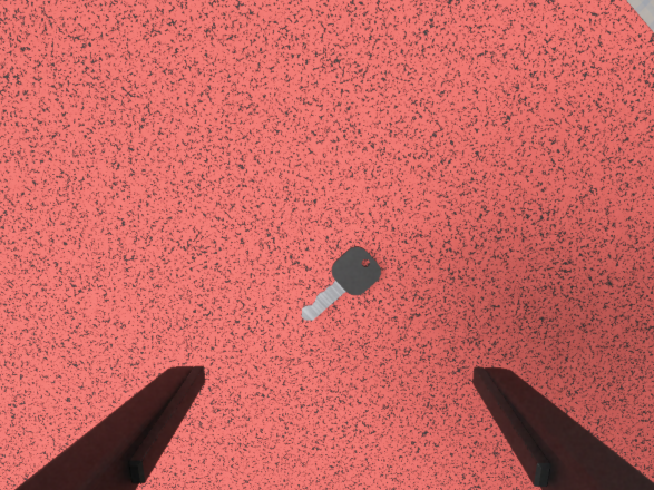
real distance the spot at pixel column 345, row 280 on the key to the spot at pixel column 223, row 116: 9.6 cm.
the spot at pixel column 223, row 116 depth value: 17.4 cm.
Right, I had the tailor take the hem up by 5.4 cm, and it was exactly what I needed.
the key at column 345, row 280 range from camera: 18.2 cm.
